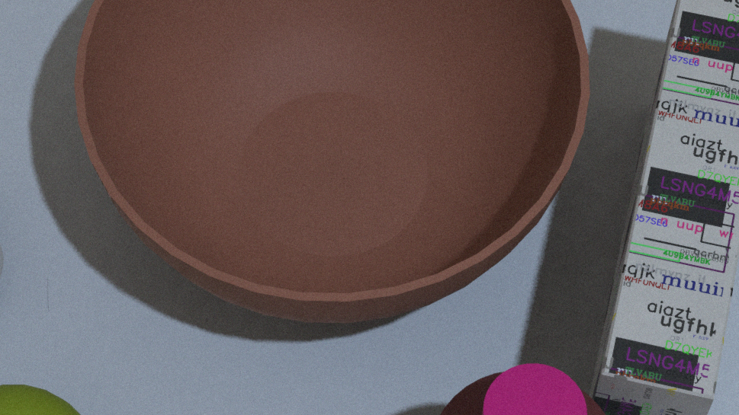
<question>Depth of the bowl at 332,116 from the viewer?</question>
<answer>76 cm.</answer>
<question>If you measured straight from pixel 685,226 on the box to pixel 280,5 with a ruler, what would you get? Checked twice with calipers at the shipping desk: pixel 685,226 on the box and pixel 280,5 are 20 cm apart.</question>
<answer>20 cm.</answer>
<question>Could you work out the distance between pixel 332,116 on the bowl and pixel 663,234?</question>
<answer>16.9 cm.</answer>
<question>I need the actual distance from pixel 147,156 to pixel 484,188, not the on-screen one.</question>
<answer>12.4 cm.</answer>
